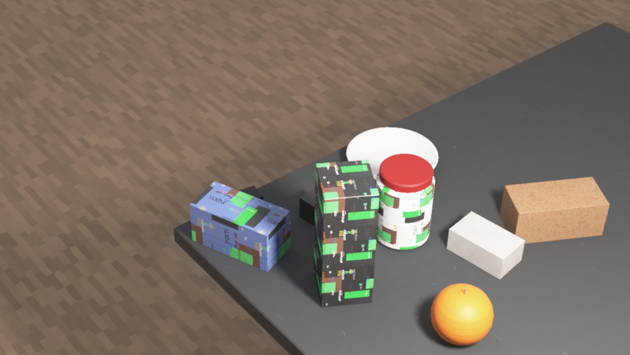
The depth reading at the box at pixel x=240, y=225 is 1.41 m.
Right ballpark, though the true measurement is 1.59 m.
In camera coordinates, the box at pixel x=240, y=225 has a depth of 1.59 m.
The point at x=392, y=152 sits 1.87 m from the camera.
